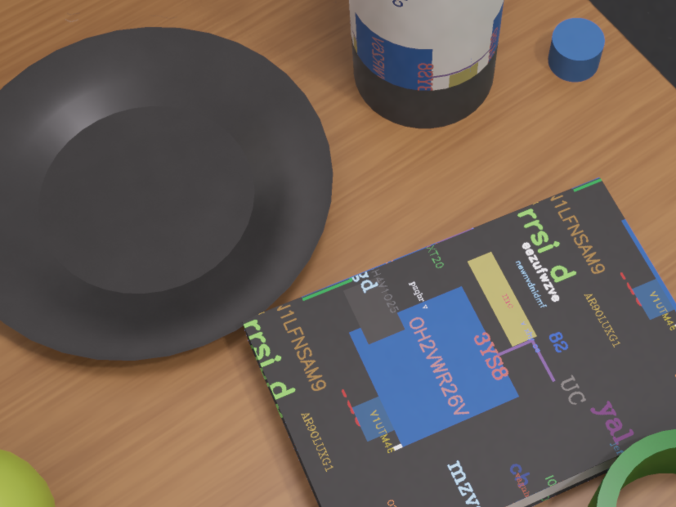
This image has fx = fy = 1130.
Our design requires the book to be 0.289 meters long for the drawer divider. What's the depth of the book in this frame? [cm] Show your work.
Real span ≈ 21.7 cm
Edges: (297, 454), (669, 294)
Span in pixels = √((669 − 297)² + (454 − 294)²) = 405 px
Depth = focal length × real span ÷ span in pixels = 1130 × 21.7 ÷ 405 = 60.5 cm
